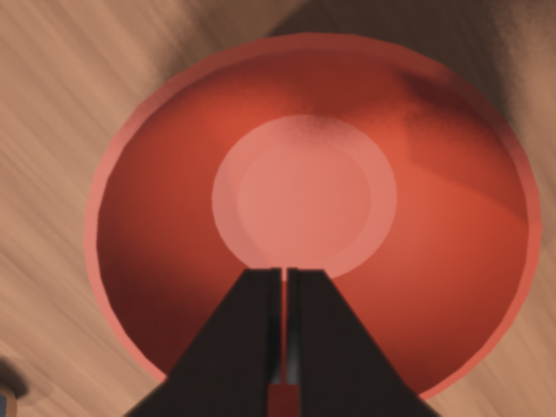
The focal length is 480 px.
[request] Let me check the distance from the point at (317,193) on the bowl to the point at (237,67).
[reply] My estimate is 2.2 inches.
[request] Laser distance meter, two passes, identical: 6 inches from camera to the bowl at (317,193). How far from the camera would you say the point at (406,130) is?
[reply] 5.3 inches.
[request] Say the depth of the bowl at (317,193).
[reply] It's 6 inches, as stated.
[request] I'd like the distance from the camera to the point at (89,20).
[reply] It's 5.3 inches away.
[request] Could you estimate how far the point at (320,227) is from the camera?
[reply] Depth: 6.2 inches.
